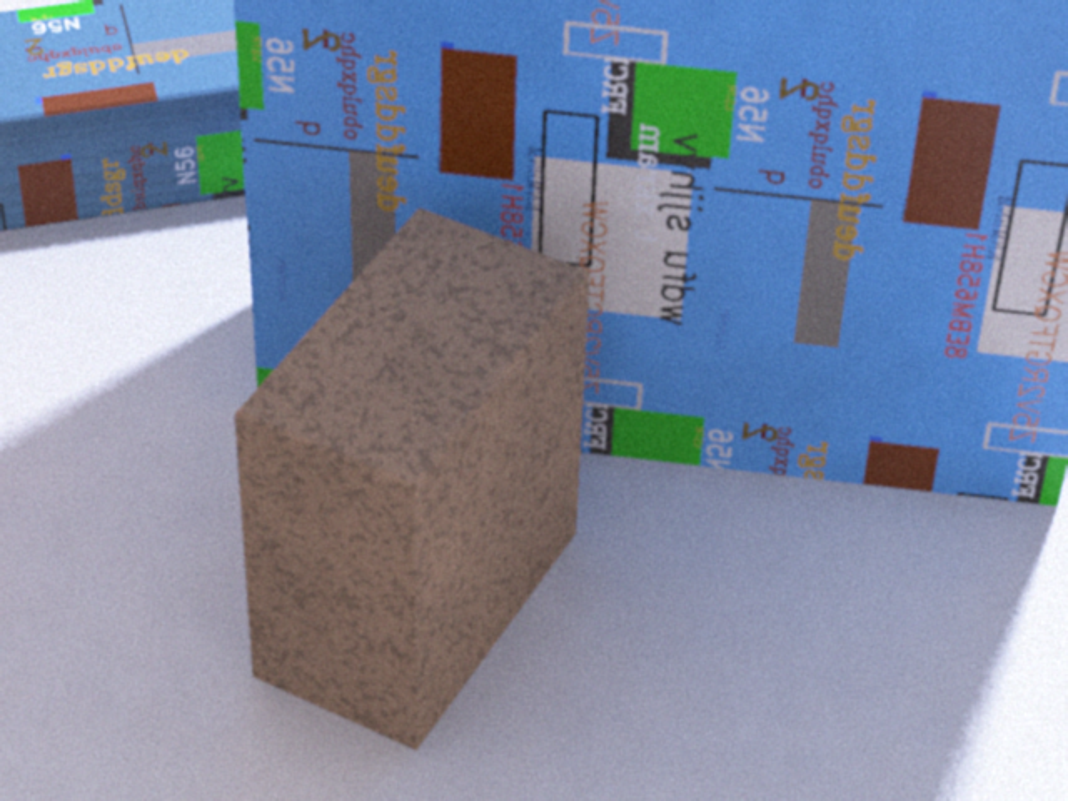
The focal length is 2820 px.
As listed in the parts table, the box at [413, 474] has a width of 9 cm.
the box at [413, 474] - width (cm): 9
